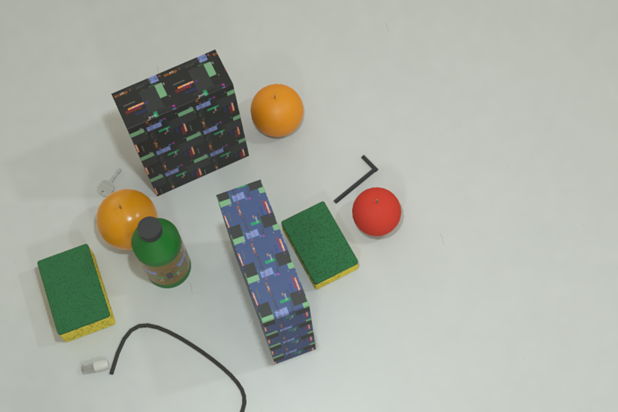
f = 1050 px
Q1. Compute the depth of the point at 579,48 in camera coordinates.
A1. Approx. 1.56 m

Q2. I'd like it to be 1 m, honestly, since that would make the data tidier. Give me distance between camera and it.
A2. Approx. 1.56 m

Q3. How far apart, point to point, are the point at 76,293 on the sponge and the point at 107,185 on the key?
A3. Approx. 0.18 m

